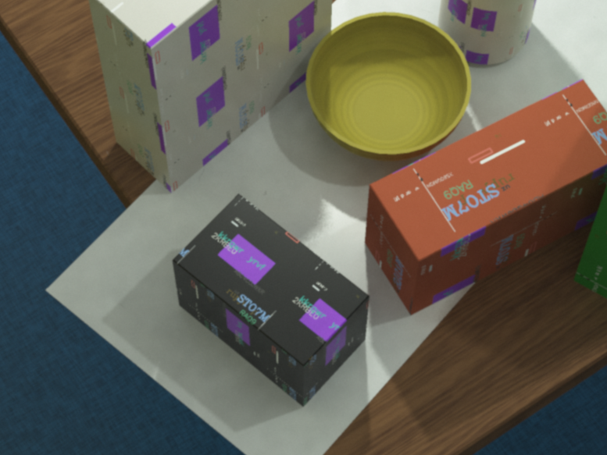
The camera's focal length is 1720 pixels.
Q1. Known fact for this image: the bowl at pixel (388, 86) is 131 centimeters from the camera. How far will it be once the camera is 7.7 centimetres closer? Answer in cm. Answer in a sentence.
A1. Going by the figure you gave, it's 123.3 centimetres.

